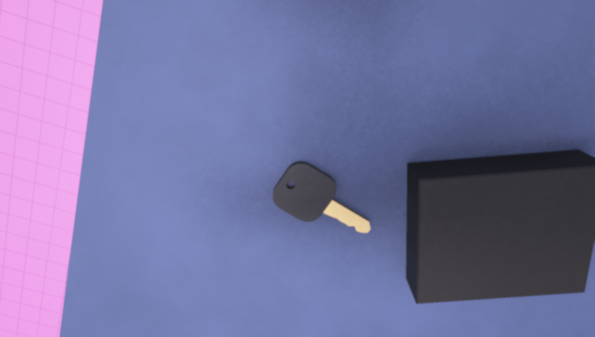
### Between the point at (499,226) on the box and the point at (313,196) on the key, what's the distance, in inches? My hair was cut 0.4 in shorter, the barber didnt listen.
3.3 in

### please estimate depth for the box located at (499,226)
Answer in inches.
7.2 in

